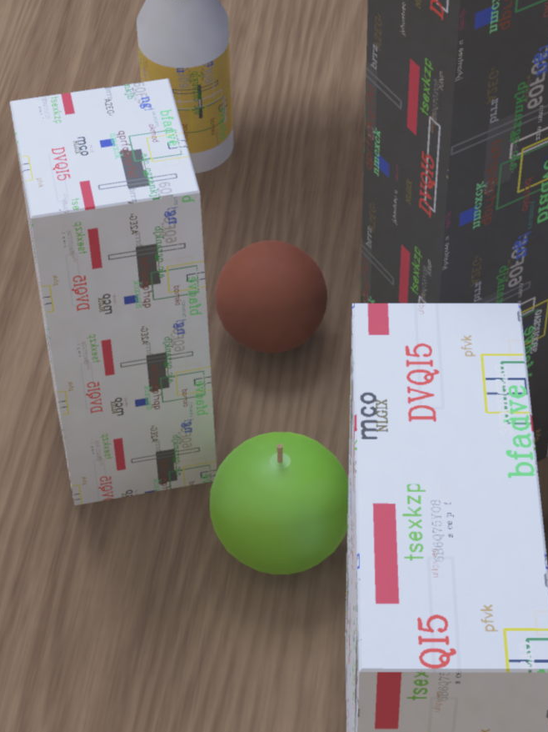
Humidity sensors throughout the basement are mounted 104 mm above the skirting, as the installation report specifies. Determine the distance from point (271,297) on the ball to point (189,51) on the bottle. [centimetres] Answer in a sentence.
Going straight from point (271,297) on the ball to point (189,51) on the bottle covers 15.7 cm.
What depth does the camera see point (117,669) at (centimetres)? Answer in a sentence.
Point (117,669) is at a depth of 82.5 cm.
